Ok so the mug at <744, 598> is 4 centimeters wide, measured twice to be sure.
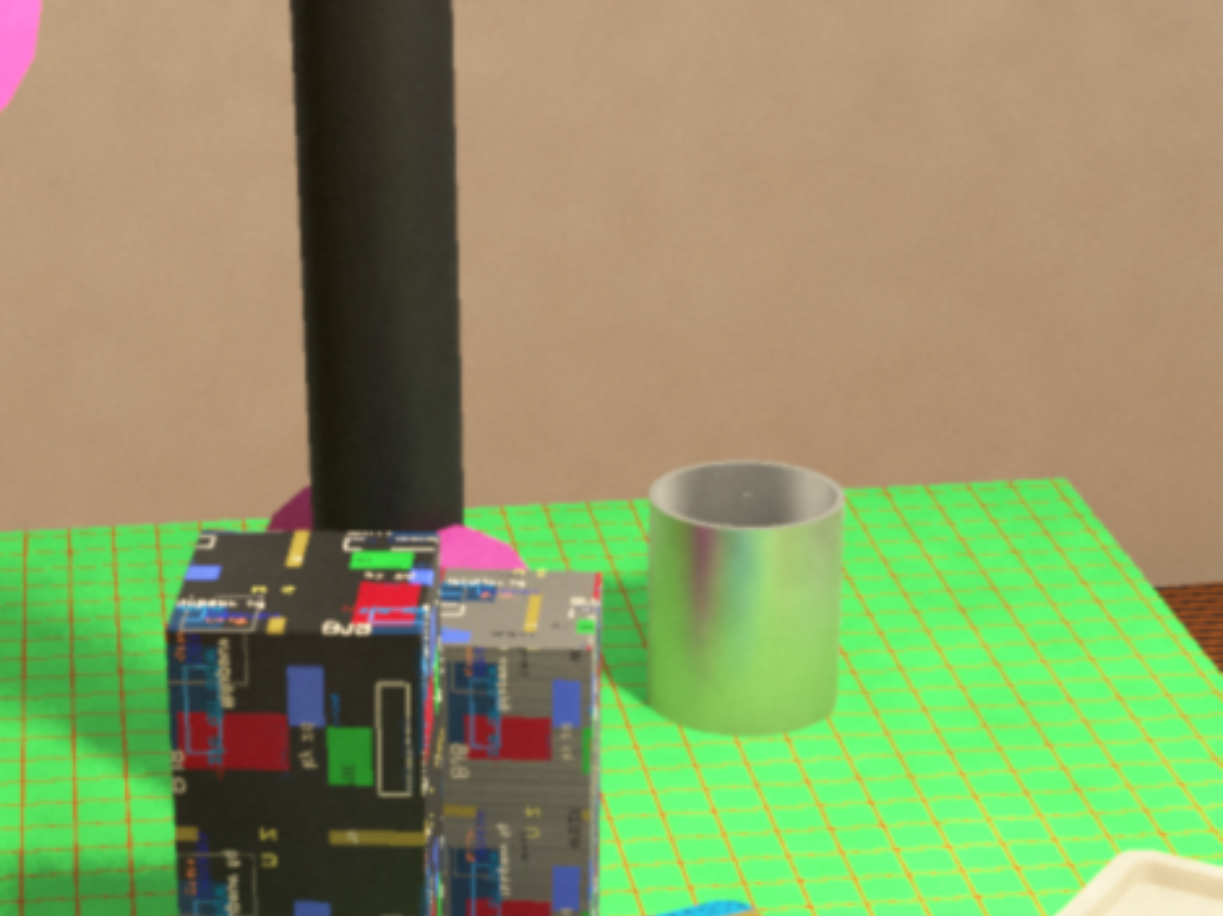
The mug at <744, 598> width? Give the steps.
Actual size ≈ 4.0 cm (given)
So the width is 4.0 cm.
